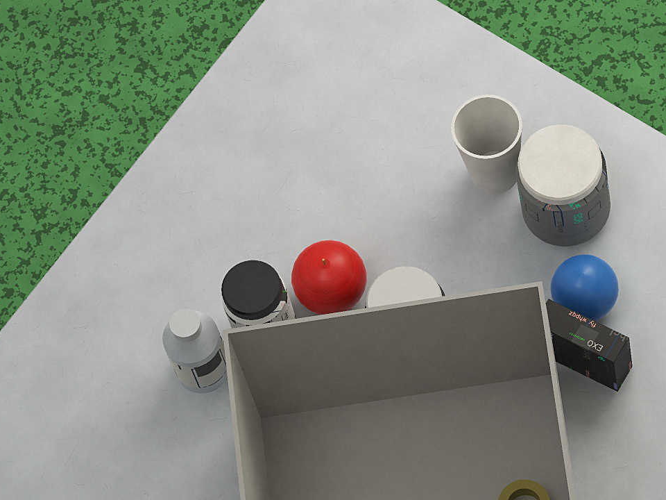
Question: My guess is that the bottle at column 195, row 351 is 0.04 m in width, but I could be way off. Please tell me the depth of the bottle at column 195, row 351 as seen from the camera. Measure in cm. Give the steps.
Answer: Actual size ≈ 5.5 cm
Edge pixels: (170, 361), (221, 339)
Size in pixels = √((221 − 170)² + (361 − 339)²) = 56 px
Focal length ≈ 3410 px
Distance from the camera = focal length × actual size ÷ size in pixels = 3410 × 5.5 ÷ 56 = 334.9 cm
